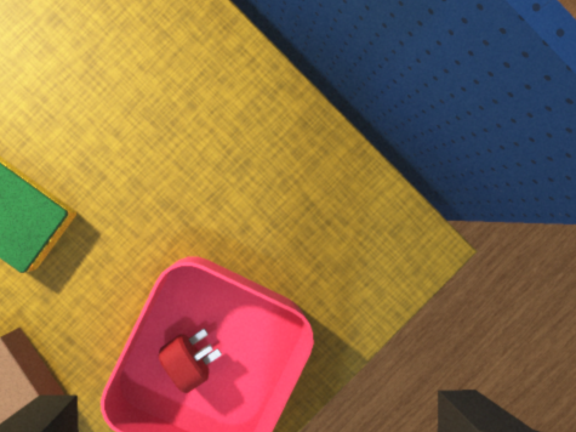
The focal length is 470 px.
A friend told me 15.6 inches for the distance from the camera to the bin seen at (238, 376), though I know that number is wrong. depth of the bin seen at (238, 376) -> approx. 16.9 inches
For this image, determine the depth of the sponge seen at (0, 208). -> approx. 15.2 inches
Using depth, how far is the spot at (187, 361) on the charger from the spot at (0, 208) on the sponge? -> approx. 8.1 inches
